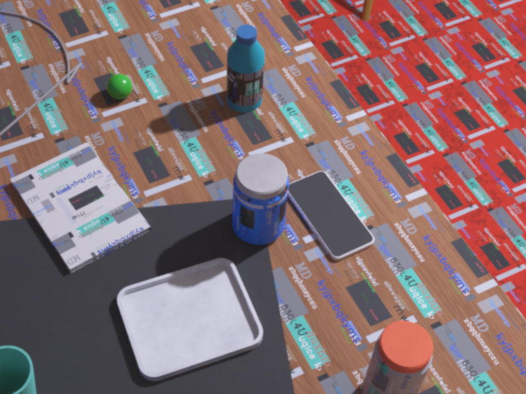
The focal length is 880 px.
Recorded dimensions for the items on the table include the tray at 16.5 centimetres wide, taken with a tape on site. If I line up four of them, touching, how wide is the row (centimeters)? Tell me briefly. Going by the figure you gave, it's 66 centimetres.
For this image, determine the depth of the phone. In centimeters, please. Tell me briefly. The camera is 125.1 centimetres from the phone.
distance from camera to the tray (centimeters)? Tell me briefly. The camera is 115.1 centimetres from the tray.
